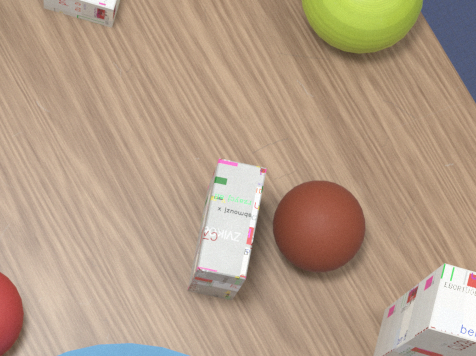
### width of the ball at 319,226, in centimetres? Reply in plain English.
For the ball at 319,226, the width is 6 centimeters.

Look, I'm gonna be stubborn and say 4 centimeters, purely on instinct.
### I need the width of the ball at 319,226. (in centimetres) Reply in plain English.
The ball at 319,226 measures 6 centimeters across.

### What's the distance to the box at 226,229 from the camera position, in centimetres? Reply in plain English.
Measured from the camera, the box at 226,229 is 94 centimeters away.

